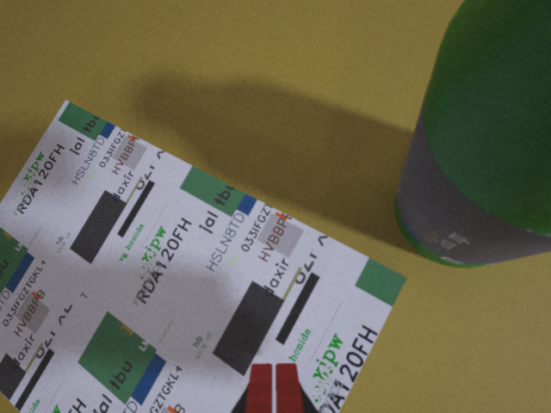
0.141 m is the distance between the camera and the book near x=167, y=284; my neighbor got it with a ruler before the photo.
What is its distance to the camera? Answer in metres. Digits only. 0.141
